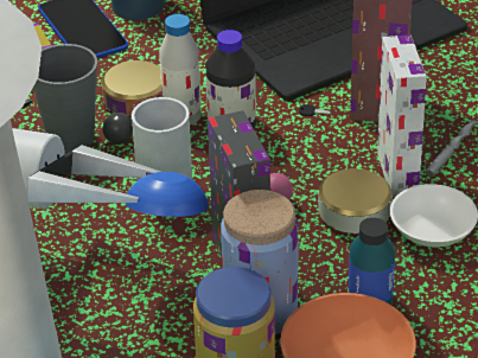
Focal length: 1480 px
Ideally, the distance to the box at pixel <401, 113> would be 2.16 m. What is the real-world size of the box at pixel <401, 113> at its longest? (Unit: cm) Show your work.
Depth: about 173.5 cm
Endpoints: (398, 194), (405, 36)
Size in the image = sqrt((405 - 398)^2 + (194 - 36)^2) = 158 px
Physical size = depth * size in the image / focal length = 173.5 * 158 / 1480 = 18.5 cm
